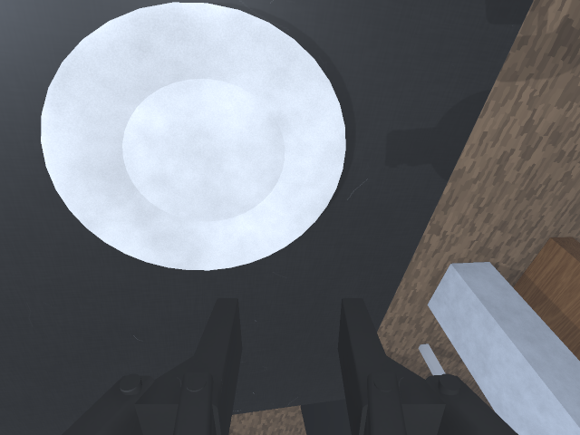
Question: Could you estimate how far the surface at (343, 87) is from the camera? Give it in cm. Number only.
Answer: 24.2

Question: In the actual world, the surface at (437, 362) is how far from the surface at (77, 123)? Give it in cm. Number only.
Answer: 191.1

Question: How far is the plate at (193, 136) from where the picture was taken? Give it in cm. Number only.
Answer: 23.7

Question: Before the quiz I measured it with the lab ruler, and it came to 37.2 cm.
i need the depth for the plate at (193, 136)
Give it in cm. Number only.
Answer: 37.2

